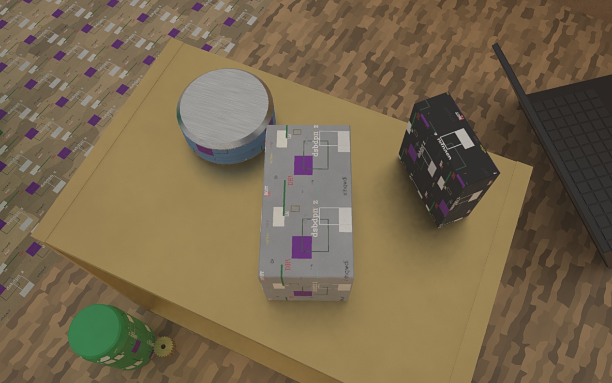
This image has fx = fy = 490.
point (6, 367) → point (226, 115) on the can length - 20.1 inches.
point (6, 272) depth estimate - 63.6 inches.
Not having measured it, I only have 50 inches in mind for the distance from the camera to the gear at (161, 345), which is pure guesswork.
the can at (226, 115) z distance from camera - 16.7 inches.
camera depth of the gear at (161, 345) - 26 inches.
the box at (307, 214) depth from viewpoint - 13.6 inches.
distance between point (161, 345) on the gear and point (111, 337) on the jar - 4.7 inches.
